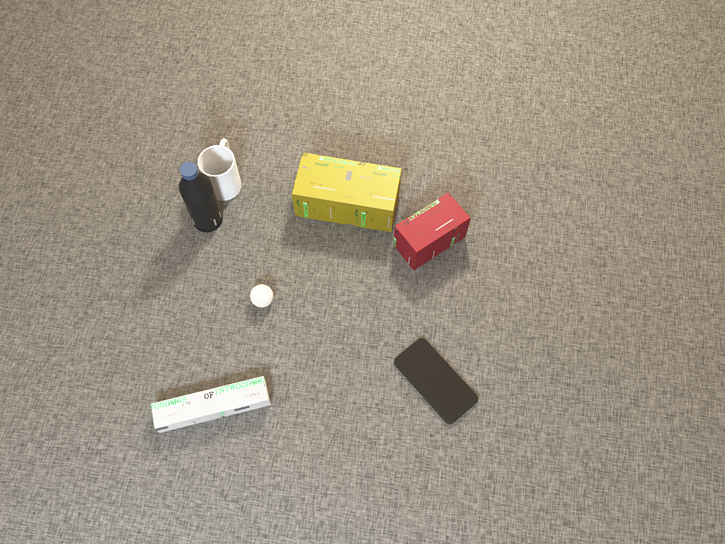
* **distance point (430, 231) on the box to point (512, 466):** 1.4 ft.
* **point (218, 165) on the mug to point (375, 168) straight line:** 1.1 ft.
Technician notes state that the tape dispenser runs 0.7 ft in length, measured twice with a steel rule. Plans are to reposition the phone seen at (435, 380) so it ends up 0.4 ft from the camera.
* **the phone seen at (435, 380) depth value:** 4.4 ft.
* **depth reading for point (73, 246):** 4.8 ft.
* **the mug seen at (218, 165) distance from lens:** 4.9 ft.
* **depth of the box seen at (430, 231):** 4.5 ft.
